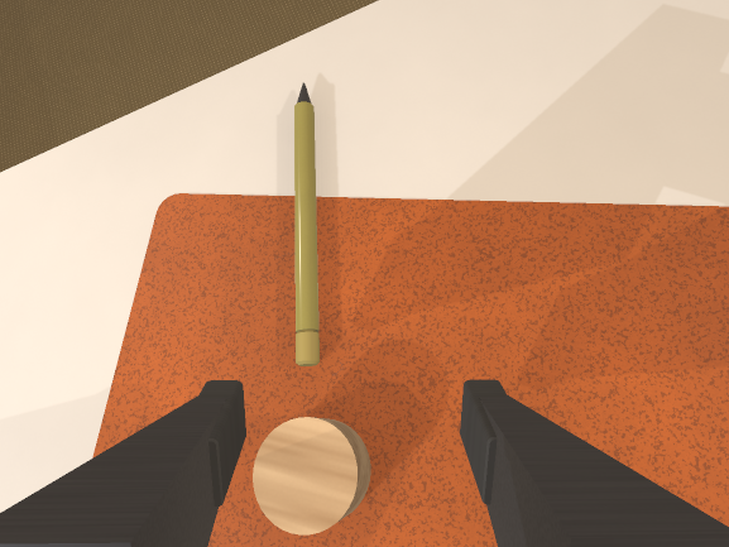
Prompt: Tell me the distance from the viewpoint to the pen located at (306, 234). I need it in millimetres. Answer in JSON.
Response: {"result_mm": 190}

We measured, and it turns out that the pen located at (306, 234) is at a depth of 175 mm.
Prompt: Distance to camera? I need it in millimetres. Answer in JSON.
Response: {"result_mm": 175}

